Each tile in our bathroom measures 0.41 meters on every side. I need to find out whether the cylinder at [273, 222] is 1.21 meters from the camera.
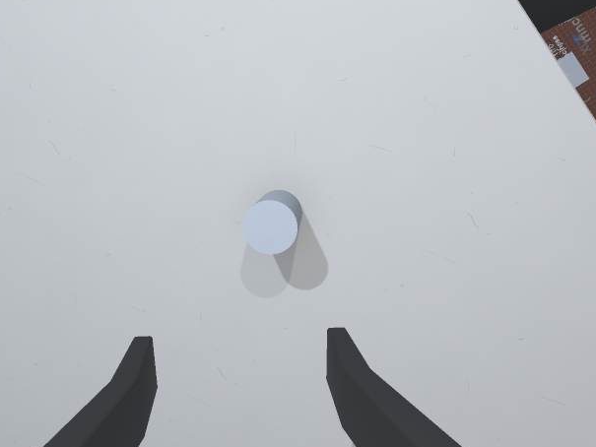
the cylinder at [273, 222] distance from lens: 0.36 meters.
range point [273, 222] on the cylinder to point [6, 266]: 0.317 meters.
